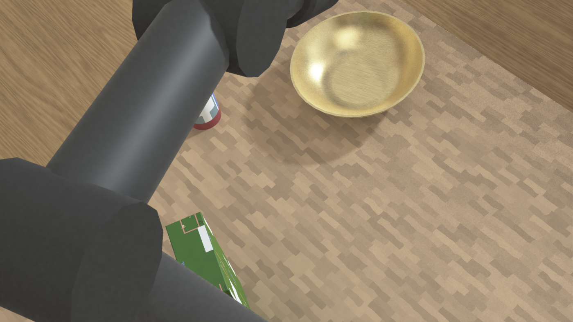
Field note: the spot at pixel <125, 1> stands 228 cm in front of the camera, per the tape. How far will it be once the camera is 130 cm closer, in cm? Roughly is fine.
98 cm

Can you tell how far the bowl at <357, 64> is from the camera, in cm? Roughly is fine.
roughly 110 cm

